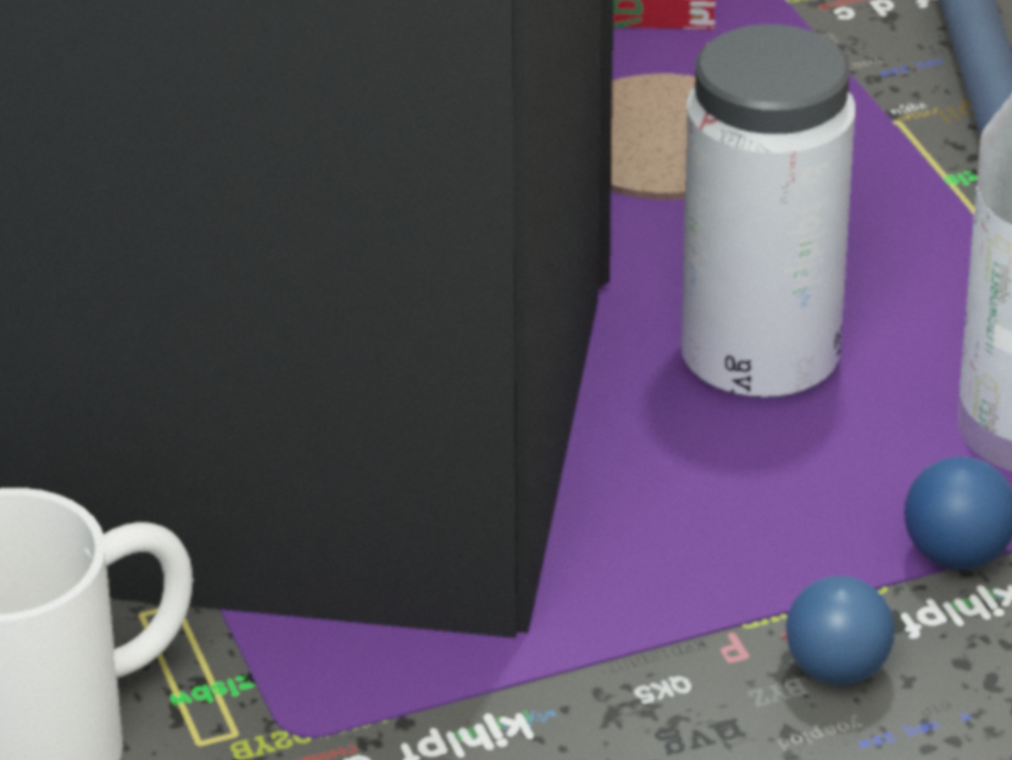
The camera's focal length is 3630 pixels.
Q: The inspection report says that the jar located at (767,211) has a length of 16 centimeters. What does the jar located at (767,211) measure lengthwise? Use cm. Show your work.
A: True size ≈ 16.0 cm, as given
Answer: 16.0 cm
